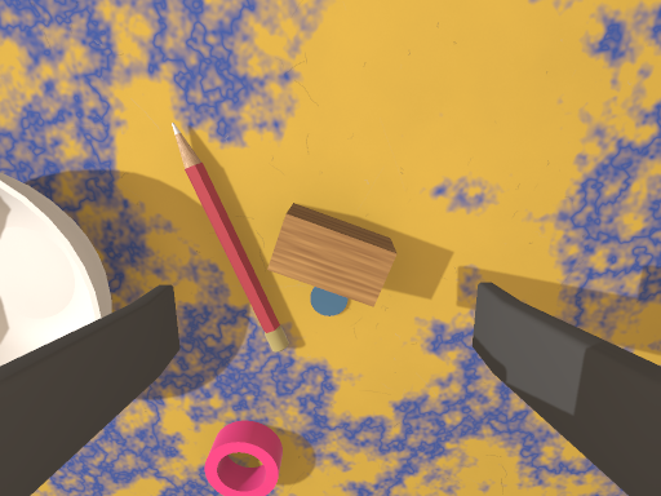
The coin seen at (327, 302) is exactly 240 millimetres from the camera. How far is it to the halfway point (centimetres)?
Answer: 12
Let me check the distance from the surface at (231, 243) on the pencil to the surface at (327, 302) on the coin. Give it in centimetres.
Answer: 6.8
